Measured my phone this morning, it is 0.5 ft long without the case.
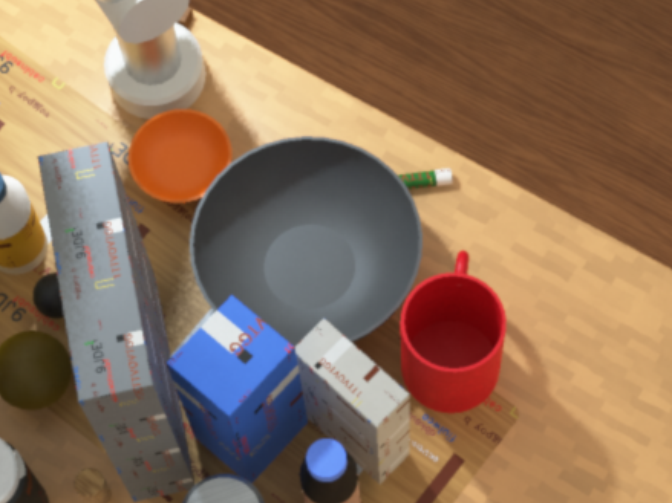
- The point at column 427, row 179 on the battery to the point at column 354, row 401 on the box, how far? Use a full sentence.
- The point at column 427, row 179 on the battery and the point at column 354, row 401 on the box are 1 ft apart.
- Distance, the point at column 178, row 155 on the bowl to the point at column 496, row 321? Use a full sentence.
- Taking depth into account, the point at column 178, row 155 on the bowl and the point at column 496, row 321 are 1.1 ft apart.
